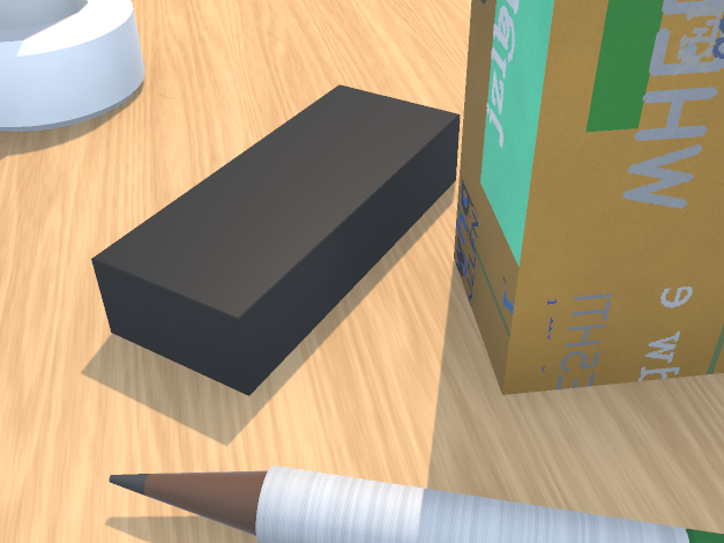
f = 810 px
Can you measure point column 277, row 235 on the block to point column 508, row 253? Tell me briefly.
Around 6.1 centimetres, point to point.

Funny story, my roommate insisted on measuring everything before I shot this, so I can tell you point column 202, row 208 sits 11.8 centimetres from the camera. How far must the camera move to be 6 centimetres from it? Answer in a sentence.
That would be 5.8 centimetres.

